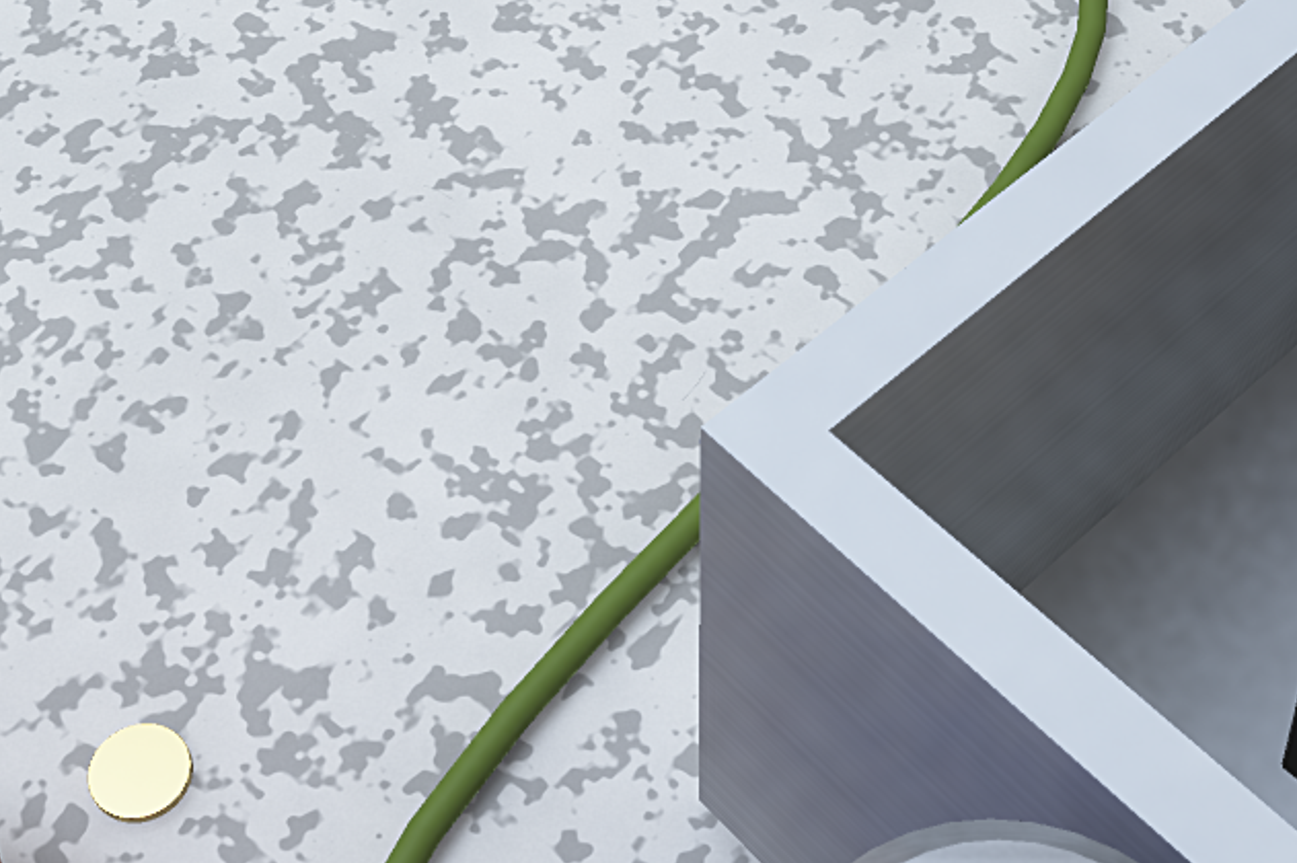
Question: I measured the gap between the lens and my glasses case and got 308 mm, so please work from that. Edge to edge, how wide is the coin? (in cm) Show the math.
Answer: Depth ≈ 36.5 cm
Opposite edges: (92, 797), (188, 749)
Size in pixels = sqrt((188 - 92)^2 + (797 - 749)^2) = 107 px
Focal length ≈ 2030 px
Actual size = depth * size in pixels / focal length = 36.5 * 107 / 2030 = 1.9 cm
